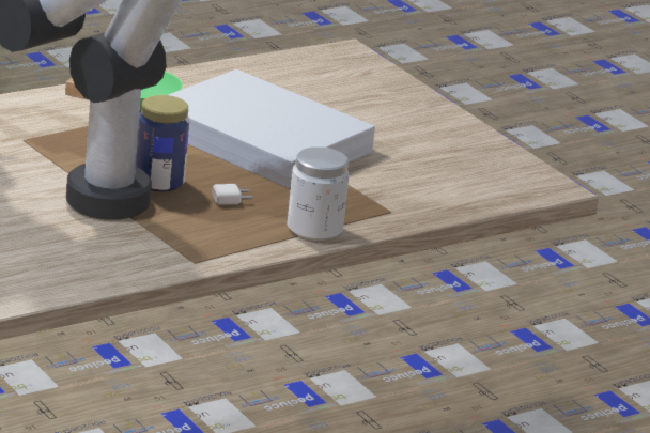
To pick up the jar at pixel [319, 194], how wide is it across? 0.07 metres.
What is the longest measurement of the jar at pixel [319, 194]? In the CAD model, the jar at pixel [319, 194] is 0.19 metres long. 0.19 metres.
